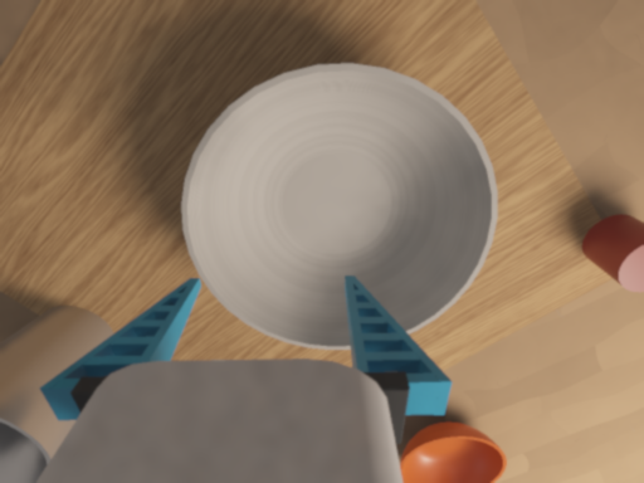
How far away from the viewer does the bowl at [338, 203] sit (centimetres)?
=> 23.3
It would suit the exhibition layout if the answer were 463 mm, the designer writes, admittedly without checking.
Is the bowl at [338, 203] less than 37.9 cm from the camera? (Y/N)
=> Y.
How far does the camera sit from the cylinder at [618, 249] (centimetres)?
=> 22.1
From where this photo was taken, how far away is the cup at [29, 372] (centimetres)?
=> 21.9
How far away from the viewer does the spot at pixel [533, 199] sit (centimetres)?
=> 23.5
